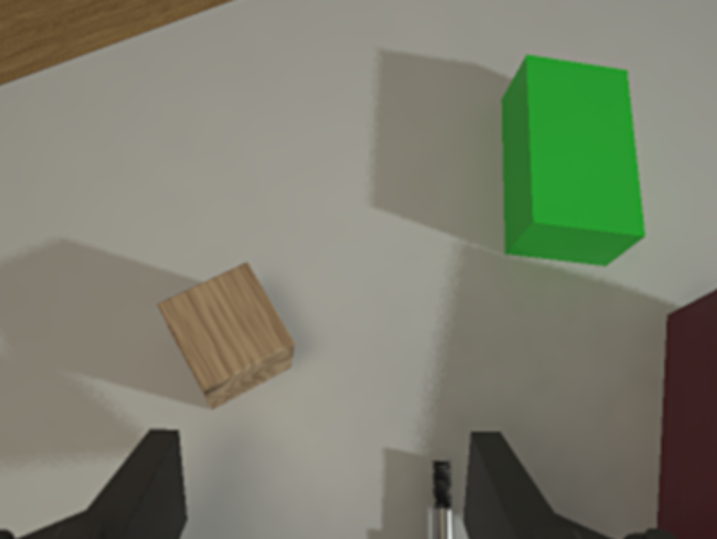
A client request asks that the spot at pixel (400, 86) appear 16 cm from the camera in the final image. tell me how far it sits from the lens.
22.3 cm
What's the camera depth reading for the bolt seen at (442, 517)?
15.5 cm
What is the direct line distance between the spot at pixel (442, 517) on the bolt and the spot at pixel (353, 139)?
12.8 cm
